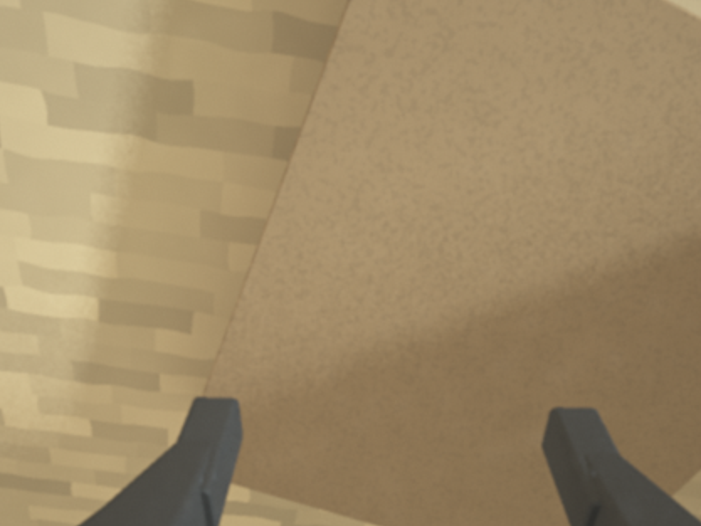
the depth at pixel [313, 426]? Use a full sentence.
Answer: Measured from the camera, pixel [313, 426] is 0.24 m away.
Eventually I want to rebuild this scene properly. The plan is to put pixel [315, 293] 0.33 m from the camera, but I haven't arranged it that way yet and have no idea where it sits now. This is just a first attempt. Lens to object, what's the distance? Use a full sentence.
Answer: Pixel [315, 293] sits 0.2 m from the camera.
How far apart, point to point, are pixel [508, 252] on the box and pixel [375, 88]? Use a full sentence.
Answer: Between pixel [508, 252] on the box and pixel [375, 88], the distance is 0.07 m.
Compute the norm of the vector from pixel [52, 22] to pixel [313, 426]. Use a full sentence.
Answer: In the real scene, pixel [52, 22] and pixel [313, 426] are separated by 0.19 m, point to point.
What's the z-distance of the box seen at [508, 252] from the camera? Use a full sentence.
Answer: The camera depth at the box seen at [508, 252] is 0.19 m.
